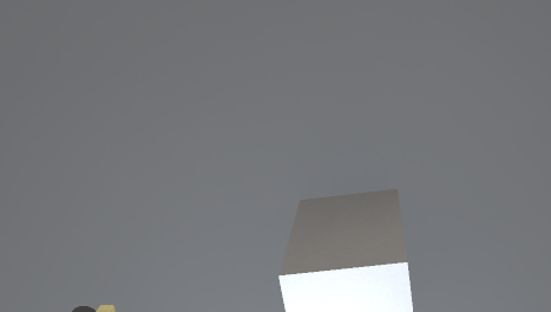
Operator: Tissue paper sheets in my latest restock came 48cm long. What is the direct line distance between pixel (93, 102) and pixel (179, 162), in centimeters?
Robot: 2.5cm
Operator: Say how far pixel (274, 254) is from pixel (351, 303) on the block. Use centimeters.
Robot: 4.6cm
